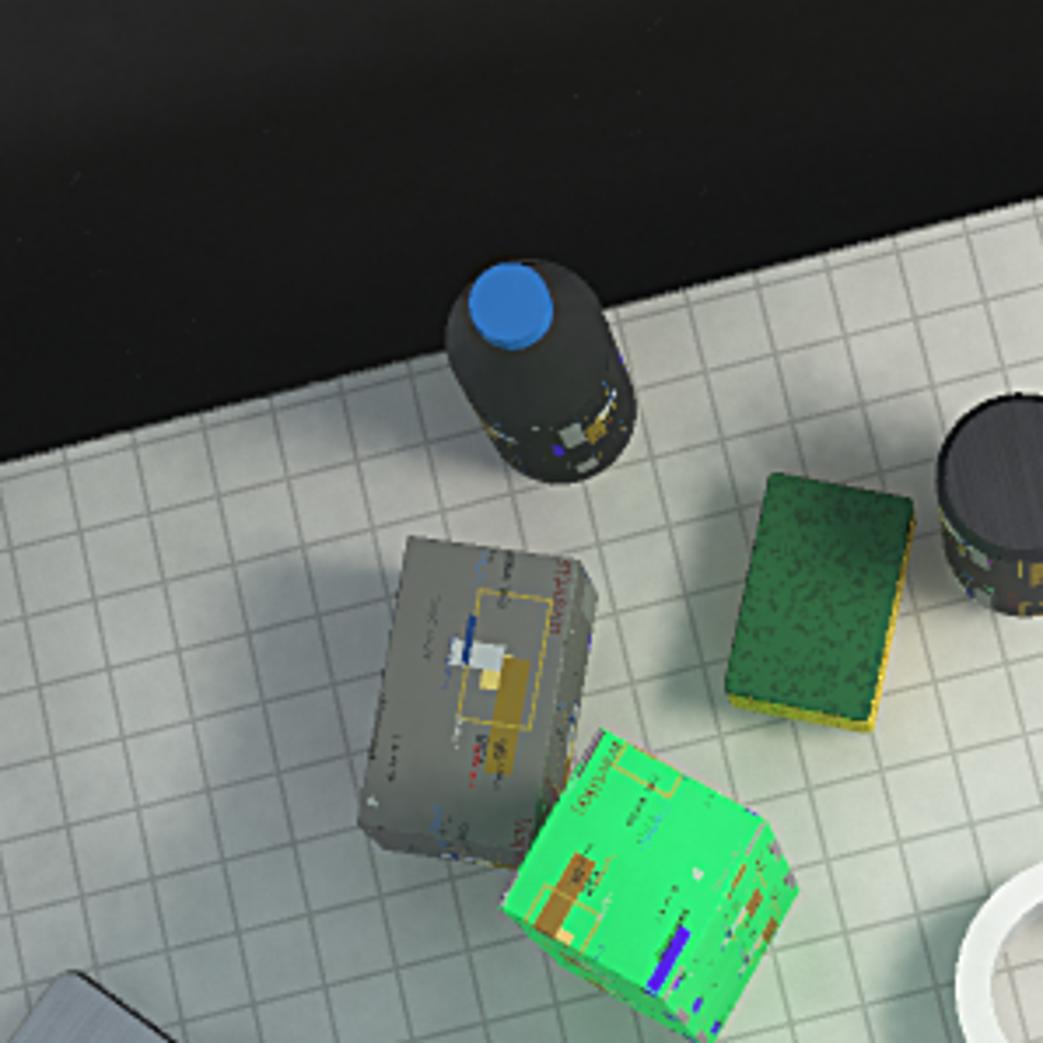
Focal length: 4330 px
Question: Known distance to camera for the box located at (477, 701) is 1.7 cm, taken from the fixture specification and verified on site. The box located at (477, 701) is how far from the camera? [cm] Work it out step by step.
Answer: 1.7 cm can't be right, so I'll go by the picture.
True span ~ 7.7 cm
Edges: (383, 688), (576, 720)
Span in pixels = sqrt((576 - 383)**2 + (720 - 688)**2) = 196 px
Distance from the camera = focal length * true span / span in pixels = 4330 * 7.7 / 196 = 170.1 cm
